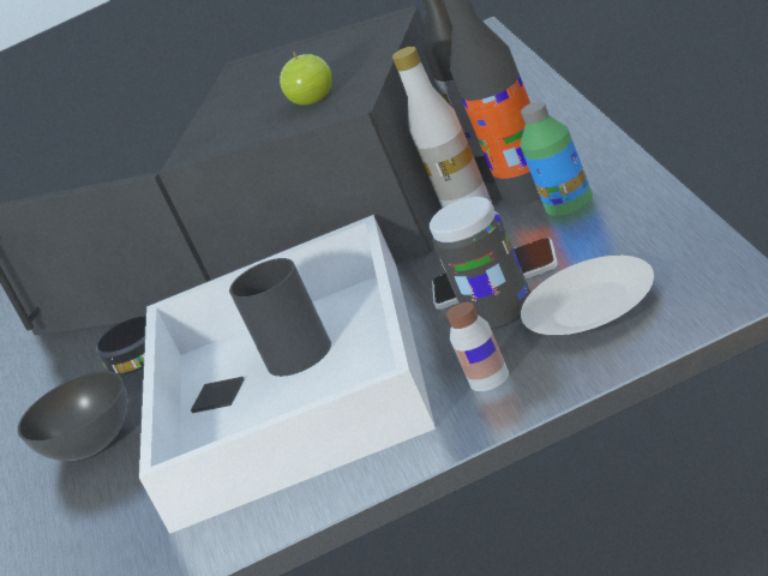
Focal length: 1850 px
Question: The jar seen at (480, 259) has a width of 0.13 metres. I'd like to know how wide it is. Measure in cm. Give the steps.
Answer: Physical size ≈ 13.0 cm (as stated)
So the width is 13.0 cm.
